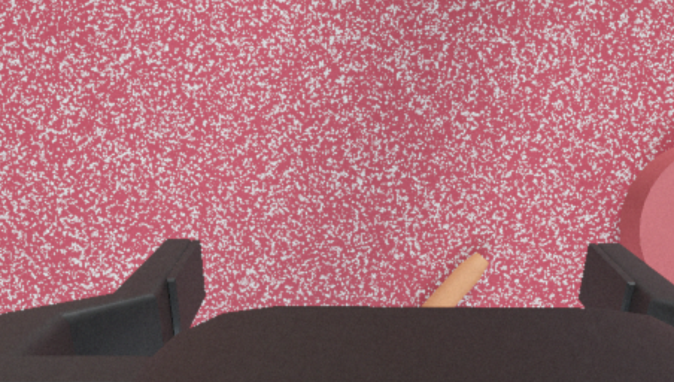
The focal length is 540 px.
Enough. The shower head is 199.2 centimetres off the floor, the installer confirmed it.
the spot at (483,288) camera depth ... 19.9 centimetres
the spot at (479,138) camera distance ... 19.5 centimetres
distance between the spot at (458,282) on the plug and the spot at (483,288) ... 1.5 centimetres
